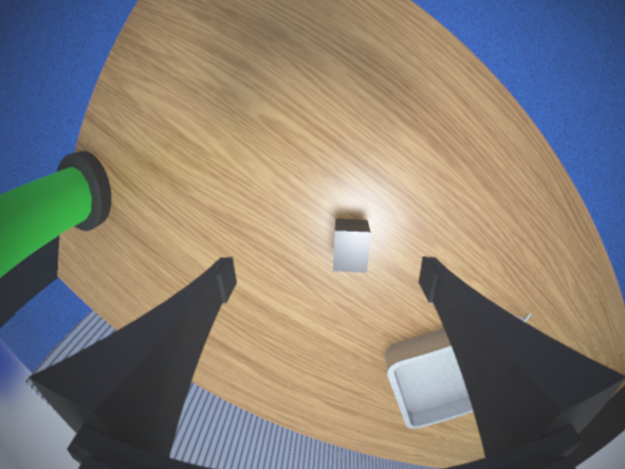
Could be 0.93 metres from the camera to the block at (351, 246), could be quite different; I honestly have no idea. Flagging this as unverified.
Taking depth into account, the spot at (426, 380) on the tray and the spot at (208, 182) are 0.343 metres apart.
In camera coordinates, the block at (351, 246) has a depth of 0.218 metres.
